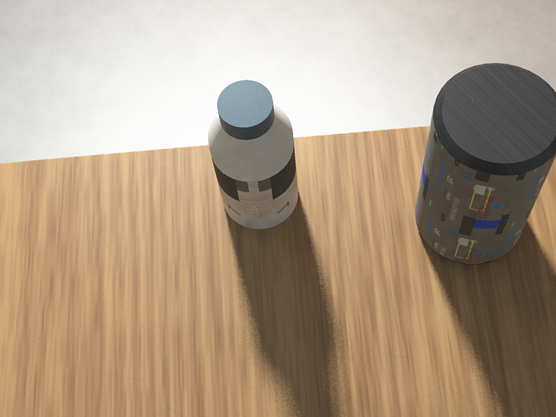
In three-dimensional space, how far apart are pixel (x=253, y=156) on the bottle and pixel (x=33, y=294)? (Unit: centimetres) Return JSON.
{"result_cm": 17.1}

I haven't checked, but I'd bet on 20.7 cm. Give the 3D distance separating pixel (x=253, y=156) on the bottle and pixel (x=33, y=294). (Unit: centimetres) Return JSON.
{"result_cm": 17.1}

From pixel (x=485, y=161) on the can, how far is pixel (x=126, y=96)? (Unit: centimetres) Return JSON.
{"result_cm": 135.2}

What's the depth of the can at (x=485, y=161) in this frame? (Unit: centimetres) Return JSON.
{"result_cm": 43.3}

